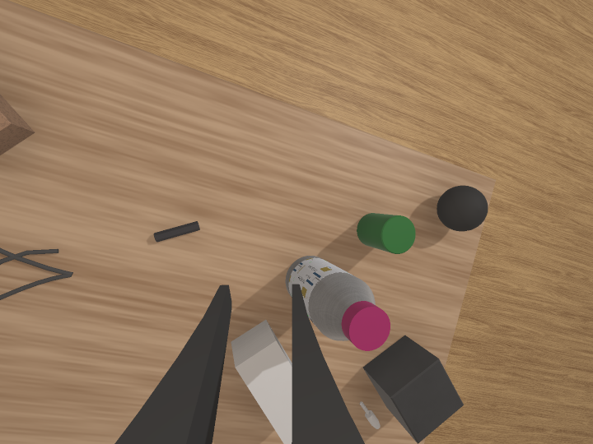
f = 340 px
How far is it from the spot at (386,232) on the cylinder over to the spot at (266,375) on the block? 16.8 cm.
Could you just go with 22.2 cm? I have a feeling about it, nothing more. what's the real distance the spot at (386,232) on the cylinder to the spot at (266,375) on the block 16.8 cm.
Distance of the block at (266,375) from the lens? 29.5 cm.
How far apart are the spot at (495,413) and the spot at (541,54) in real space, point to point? 169.1 cm.
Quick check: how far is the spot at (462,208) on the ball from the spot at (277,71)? 106.7 cm.
